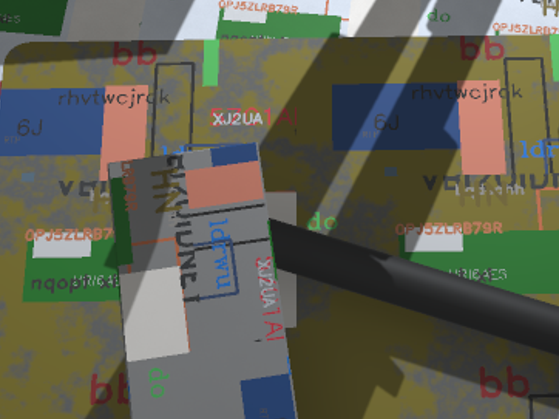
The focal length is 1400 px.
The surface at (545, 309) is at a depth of 72.1 centimetres.
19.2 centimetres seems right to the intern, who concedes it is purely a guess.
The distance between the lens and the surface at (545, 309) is 72.1 centimetres.
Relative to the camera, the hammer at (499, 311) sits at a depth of 72.2 centimetres.
